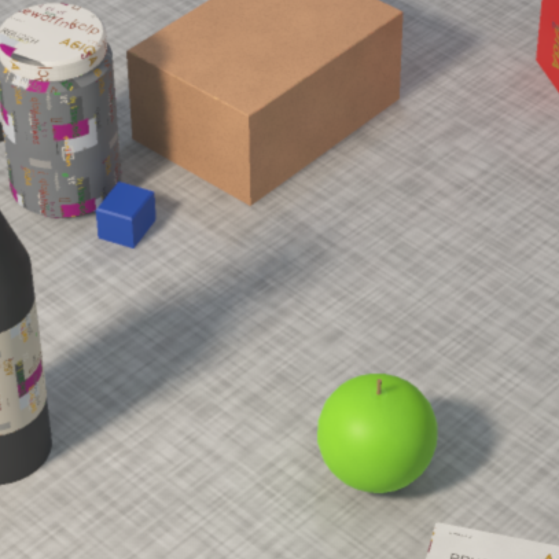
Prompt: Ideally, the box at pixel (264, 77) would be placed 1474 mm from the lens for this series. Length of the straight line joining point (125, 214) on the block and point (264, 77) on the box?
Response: About 129 mm

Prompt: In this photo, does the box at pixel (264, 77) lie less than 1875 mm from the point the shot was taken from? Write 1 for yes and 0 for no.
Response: 1

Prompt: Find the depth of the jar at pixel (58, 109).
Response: About 1223 mm

